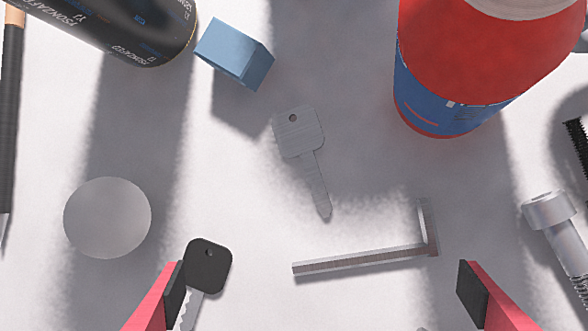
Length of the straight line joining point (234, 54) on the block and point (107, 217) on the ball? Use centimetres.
9.3

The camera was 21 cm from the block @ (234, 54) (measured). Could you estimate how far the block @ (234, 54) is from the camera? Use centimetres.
21

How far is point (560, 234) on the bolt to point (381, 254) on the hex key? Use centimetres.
7.4

